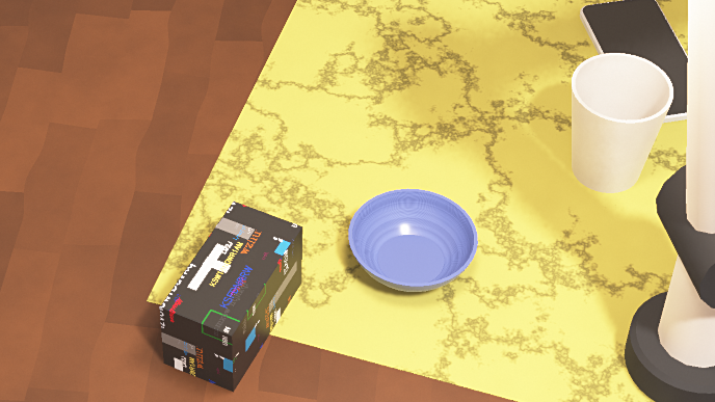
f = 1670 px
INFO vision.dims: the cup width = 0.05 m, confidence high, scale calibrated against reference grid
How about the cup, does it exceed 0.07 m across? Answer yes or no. No
